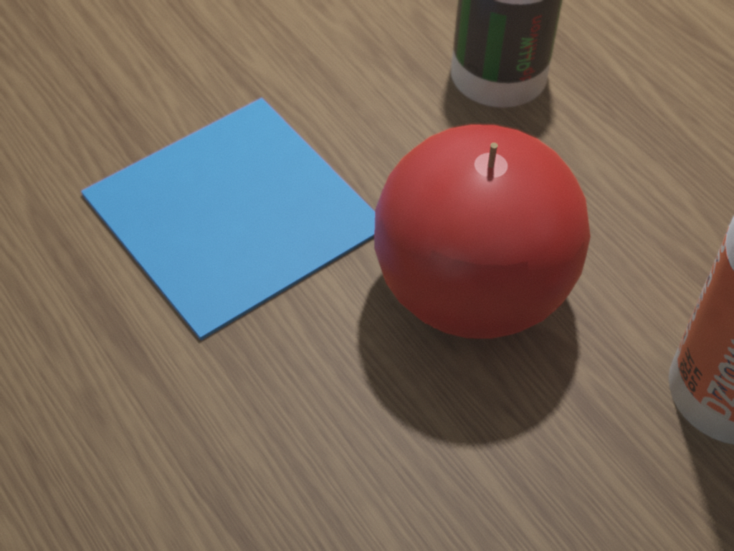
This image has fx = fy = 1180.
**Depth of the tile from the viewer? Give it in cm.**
Its depth is about 49.3 cm.

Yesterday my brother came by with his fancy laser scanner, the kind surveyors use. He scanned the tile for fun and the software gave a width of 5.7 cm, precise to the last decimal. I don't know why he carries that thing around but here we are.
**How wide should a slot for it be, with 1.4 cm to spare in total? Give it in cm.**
It works out to 7.1 cm.

